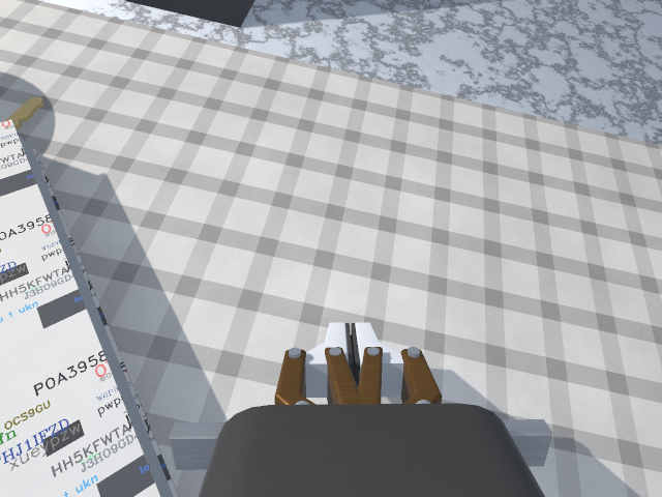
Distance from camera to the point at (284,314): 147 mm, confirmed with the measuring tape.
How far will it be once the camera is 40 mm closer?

107 mm

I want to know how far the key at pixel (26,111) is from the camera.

roughly 177 mm

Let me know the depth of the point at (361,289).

roughly 156 mm

